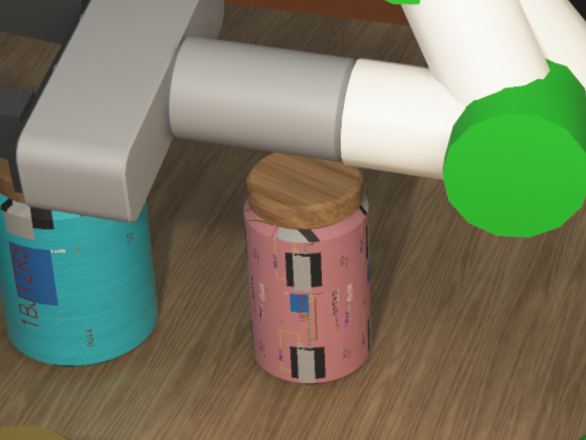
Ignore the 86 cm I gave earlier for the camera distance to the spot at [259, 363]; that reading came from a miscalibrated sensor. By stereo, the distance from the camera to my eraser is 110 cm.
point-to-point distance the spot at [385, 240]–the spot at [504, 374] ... 14.8 cm
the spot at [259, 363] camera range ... 100.3 cm
